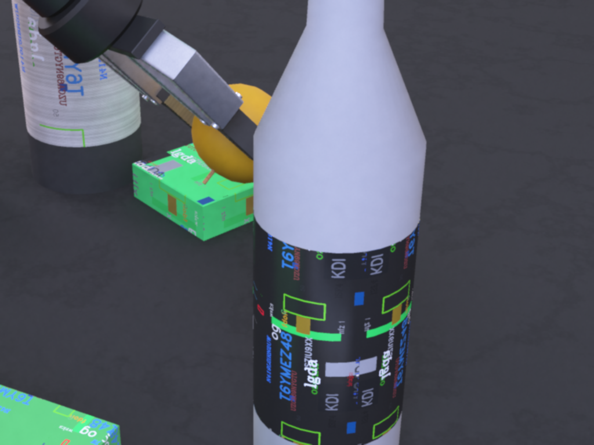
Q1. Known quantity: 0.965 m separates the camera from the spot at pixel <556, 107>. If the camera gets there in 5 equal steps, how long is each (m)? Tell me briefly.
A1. That comes to 0.193 m.

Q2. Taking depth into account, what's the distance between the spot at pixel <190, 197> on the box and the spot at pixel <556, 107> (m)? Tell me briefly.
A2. Straight line: 0.401 m.

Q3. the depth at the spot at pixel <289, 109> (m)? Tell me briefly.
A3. 0.43 m.

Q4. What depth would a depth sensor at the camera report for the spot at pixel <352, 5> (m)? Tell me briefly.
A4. Depth: 0.411 m.

